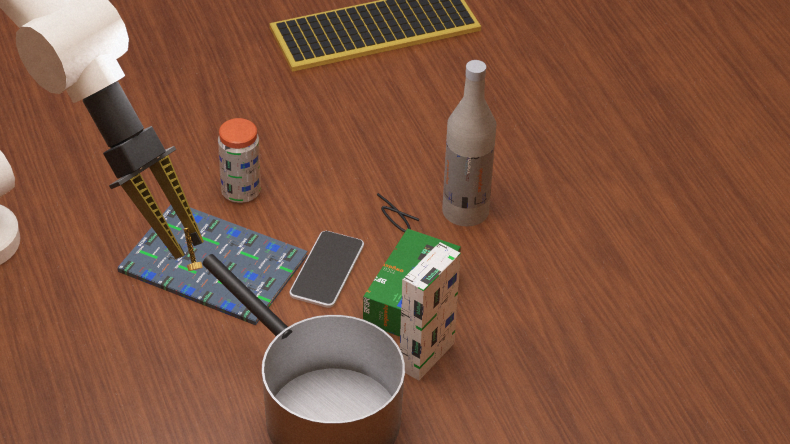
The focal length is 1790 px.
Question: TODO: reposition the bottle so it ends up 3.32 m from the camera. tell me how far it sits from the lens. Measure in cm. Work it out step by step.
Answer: Physical span ≈ 7.4 cm
Opposite edges: (446, 141), (494, 145)
Apparent span = √((494 − 446)² + (145 − 141)²) = 48 px
Depth = focal length × physical span ÷ apparent span = 1790 × 7.4 ÷ 48 = 276.0 cm
